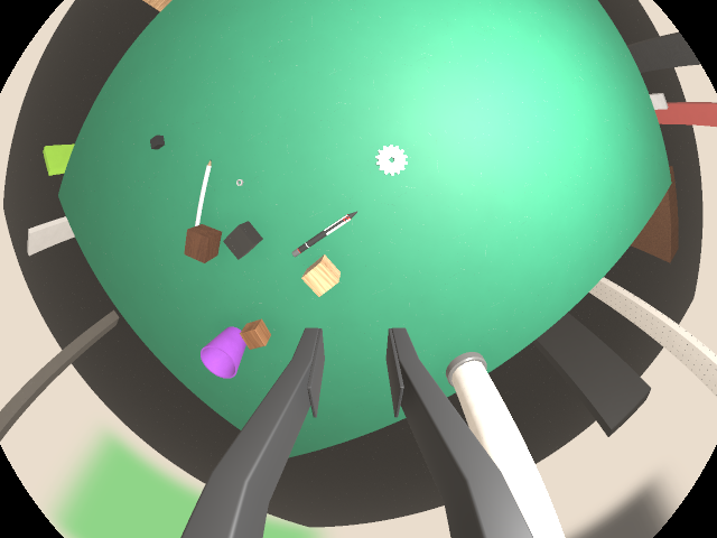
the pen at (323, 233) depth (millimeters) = 364
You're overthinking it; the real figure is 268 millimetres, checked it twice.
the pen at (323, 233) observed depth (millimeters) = 268
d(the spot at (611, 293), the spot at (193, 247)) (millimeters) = 1206
